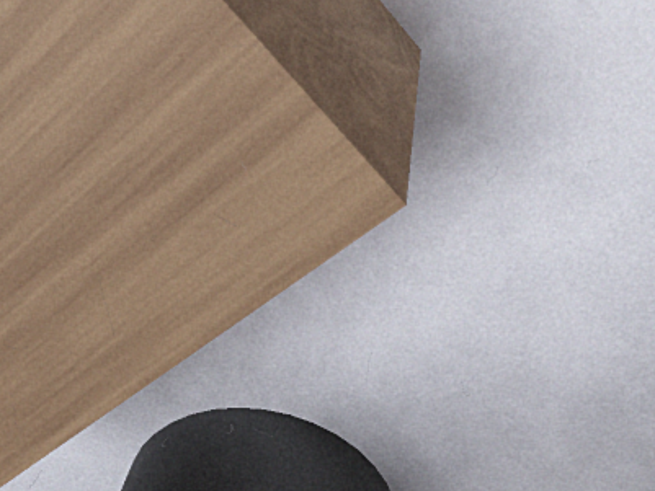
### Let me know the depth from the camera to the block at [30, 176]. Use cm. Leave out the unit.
9

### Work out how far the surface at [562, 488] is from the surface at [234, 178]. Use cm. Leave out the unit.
11

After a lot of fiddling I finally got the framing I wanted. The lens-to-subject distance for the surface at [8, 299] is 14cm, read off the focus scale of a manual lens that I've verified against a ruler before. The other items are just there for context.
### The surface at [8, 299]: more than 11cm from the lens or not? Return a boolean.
True

